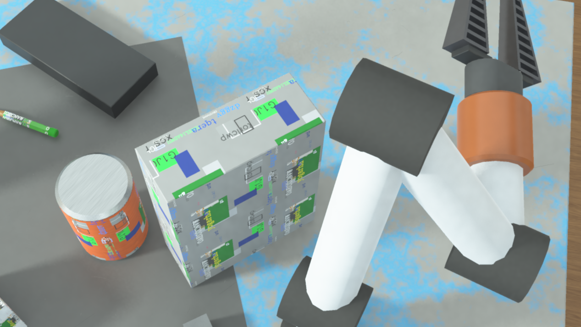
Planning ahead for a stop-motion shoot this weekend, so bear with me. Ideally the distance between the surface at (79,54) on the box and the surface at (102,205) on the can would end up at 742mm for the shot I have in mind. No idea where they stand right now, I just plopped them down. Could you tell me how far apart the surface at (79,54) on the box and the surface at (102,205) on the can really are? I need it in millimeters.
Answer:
Around 264mm.
